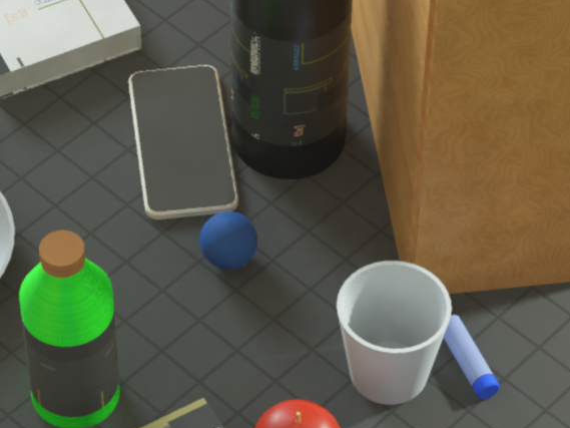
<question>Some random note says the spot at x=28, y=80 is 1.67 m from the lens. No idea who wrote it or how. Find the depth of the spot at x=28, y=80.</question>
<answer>roughly 1.93 m</answer>
